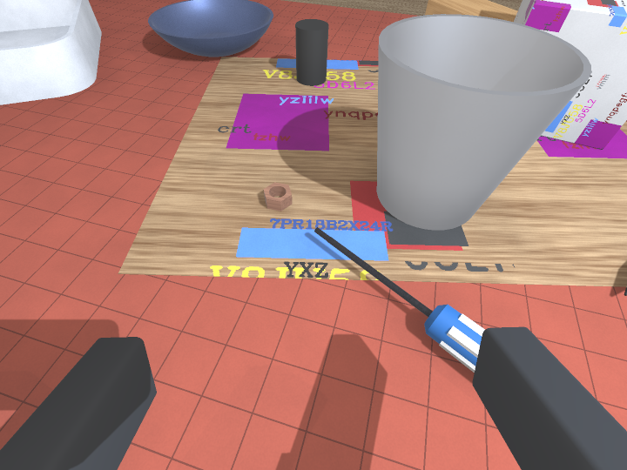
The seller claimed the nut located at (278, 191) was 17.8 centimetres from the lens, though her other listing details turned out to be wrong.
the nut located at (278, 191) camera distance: 21.5 centimetres
